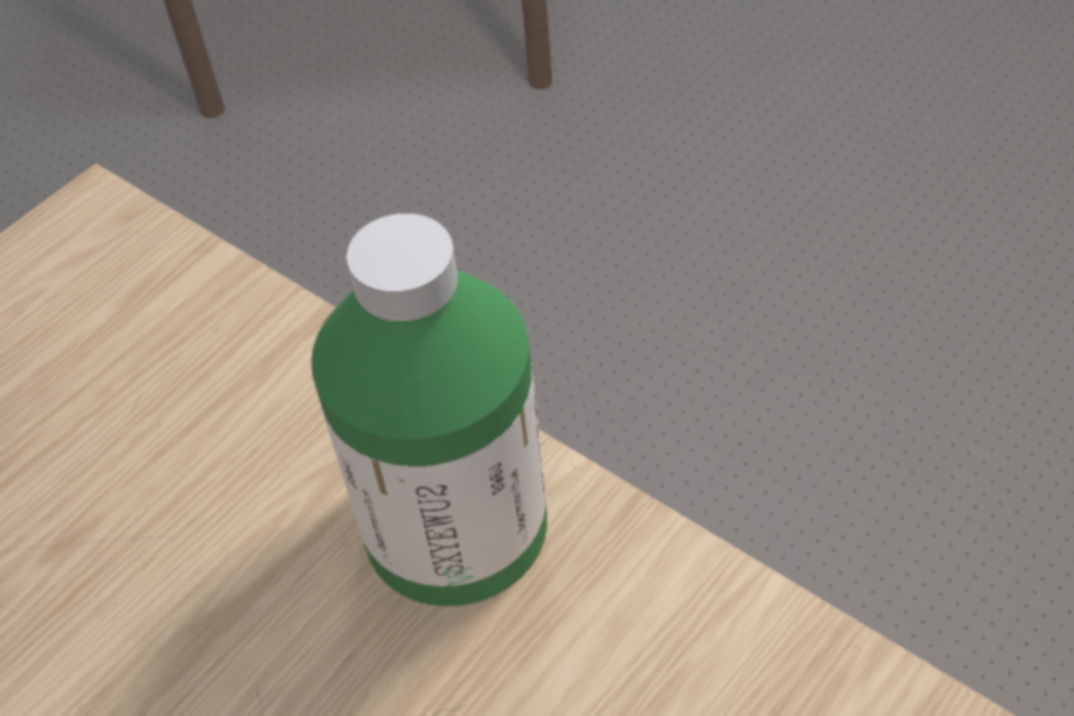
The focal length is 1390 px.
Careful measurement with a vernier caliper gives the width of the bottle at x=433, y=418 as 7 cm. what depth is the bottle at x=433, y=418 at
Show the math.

Physical size ≈ 7.0 cm, as given
Opposite edges: (332, 439), (532, 379)
Apparent size = √((532 − 332)² + (439 − 379)²) = 209 px
Depth = focal length × physical size / apparent size = 1390 × 7.0 / 209 = 46.6 cm
